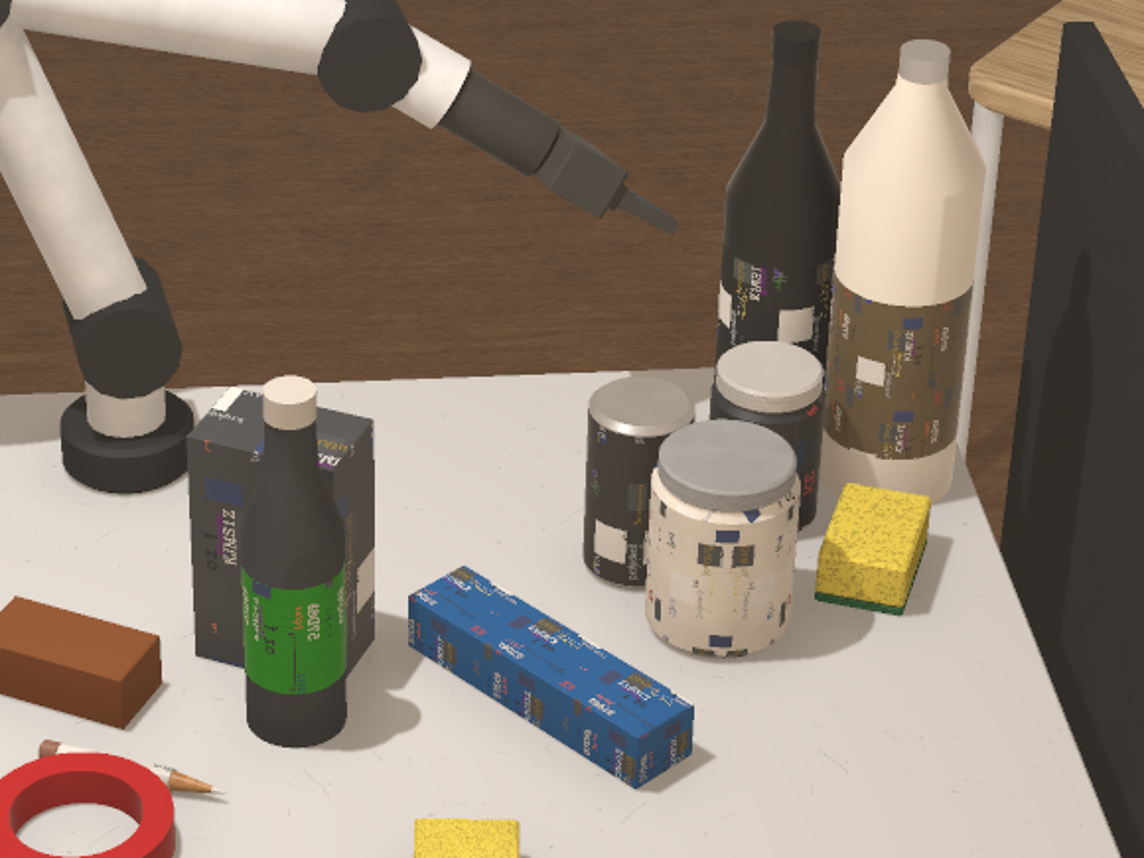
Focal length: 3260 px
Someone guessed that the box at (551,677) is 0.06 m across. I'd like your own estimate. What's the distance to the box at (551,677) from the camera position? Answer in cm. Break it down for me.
Physical size ≈ 5.8 cm
Endpoints: (524, 716), (575, 634)
Size in pixels = sqrt((575 - 524)^2 + (716 - 634)^2) = 97 px
Distance from the camera = focal length * physical size / size in pixels = 3260 * 5.8 / 97 = 194.9 cm
